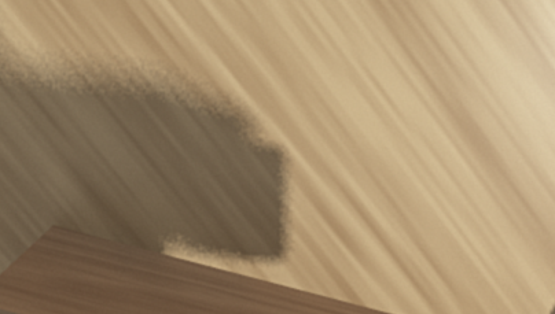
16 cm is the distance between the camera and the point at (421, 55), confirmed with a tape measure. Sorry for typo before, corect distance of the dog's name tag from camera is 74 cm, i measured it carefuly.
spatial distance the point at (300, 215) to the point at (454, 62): 5 cm
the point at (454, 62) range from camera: 16 cm
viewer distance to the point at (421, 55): 16 cm
